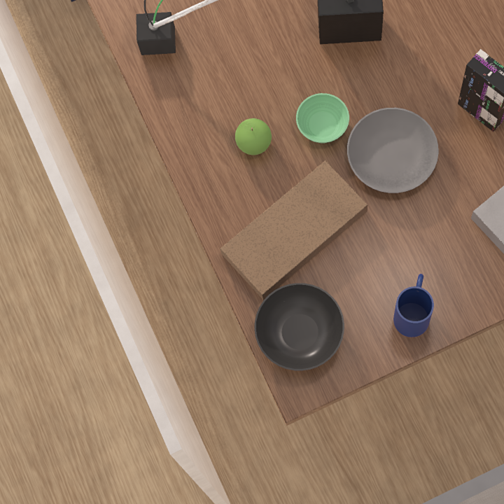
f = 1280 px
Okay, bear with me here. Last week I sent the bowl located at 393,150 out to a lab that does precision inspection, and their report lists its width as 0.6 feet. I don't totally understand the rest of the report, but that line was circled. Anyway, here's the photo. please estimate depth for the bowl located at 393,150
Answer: The scene depth at the bowl located at 393,150 is 8.6 feet.
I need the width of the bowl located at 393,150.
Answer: The width across the bowl located at 393,150 works out to 0.6 feet.
